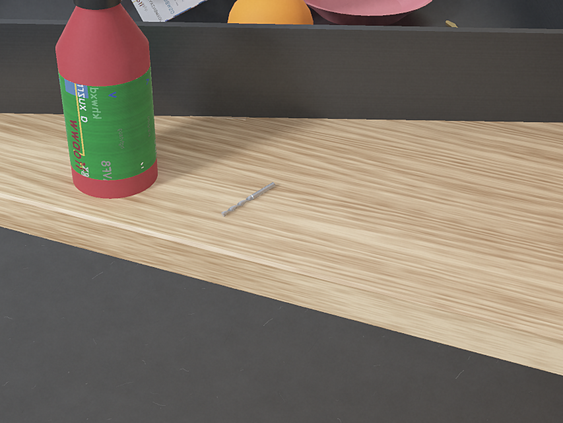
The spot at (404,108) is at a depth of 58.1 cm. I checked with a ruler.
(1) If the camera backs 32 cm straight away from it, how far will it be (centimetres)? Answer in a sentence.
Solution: Going by the figure you gave, it's 90.1 cm.
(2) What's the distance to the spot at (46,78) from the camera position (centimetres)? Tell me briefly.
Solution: 57.1 cm from the camera.
